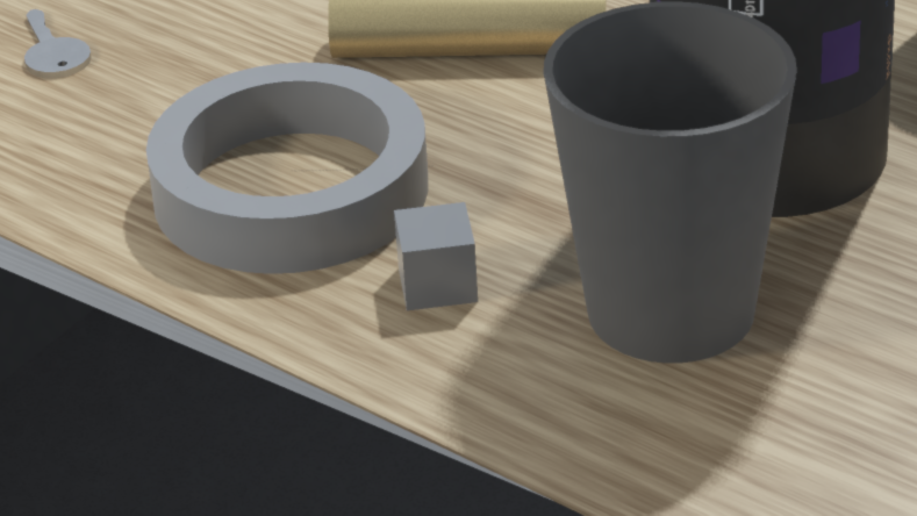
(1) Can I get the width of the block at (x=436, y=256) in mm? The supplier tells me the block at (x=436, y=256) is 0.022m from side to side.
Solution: 22mm
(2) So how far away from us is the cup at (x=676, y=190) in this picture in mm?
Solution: 638mm
